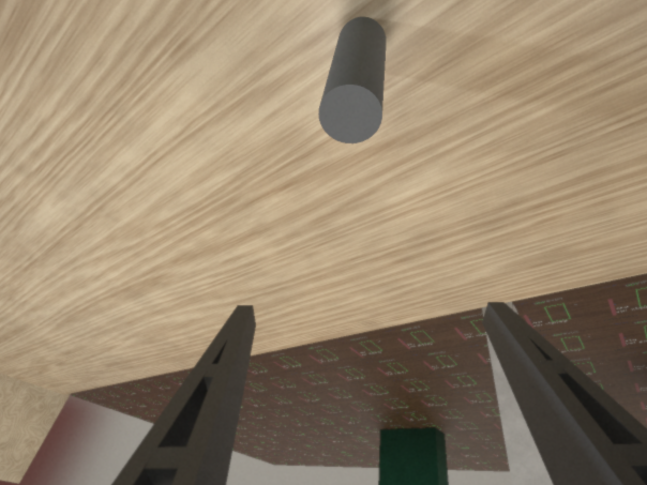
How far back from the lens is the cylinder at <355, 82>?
about 0.124 m
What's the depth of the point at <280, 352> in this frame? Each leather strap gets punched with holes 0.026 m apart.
about 2.115 m
